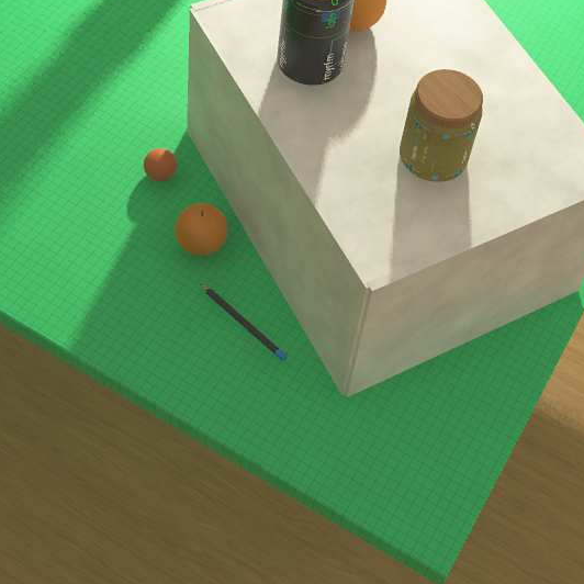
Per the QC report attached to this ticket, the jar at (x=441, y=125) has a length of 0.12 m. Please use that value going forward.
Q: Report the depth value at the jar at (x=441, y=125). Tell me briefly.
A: That's 1.3 m.
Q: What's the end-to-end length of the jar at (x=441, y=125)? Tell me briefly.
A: It's 0.12 m long.
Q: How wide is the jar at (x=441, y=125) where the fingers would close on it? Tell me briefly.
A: 0.07 m wide.
